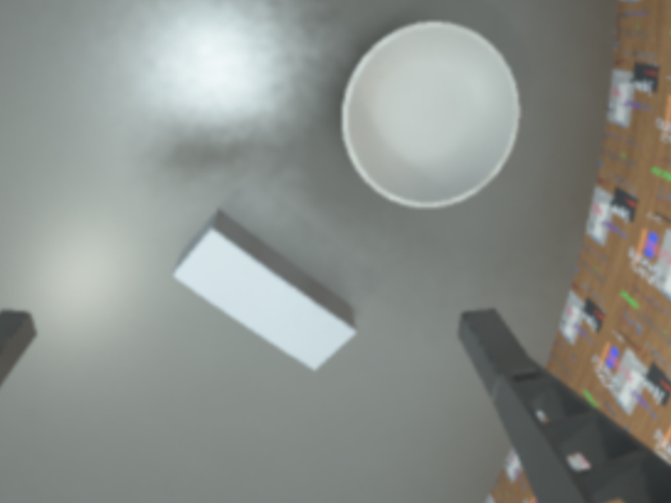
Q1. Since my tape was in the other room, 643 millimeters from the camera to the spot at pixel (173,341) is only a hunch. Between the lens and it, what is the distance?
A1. 374 millimeters or so.

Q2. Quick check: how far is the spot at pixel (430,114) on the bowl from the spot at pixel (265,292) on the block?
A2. That's roughly 161 millimeters.

